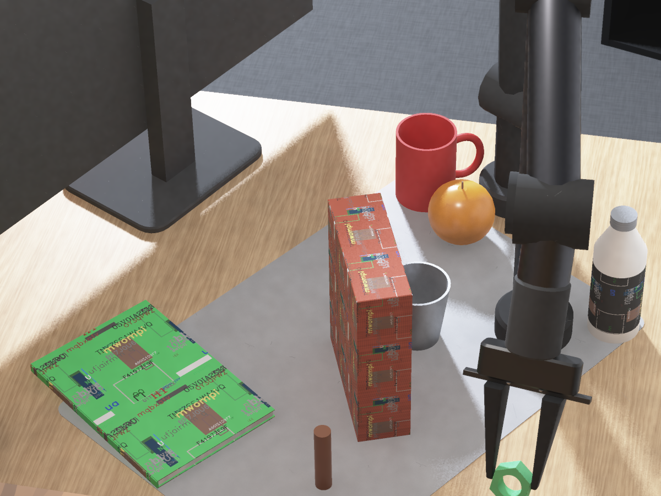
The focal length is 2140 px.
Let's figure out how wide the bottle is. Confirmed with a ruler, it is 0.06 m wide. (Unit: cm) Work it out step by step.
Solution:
Actual span ≈ 6.0 cm, as given
No estimate is needed, so the answer is 6.0 cm.
